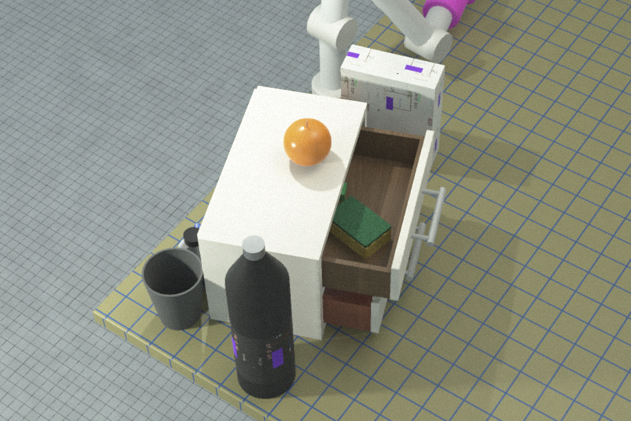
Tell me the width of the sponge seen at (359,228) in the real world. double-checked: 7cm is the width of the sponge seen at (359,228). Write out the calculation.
True span = 7.0 cm (given)
There's nothing to calculate: the width is 7.0 cm.
